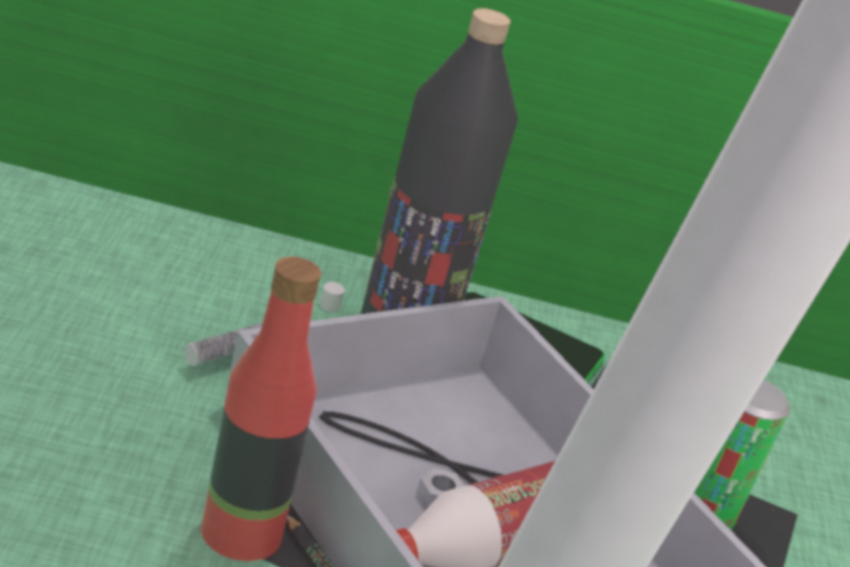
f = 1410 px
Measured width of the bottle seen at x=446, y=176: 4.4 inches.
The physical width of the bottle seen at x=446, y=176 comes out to 4.4 inches.
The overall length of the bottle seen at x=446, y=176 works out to 13.4 inches.
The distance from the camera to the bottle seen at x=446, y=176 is 59.7 inches.
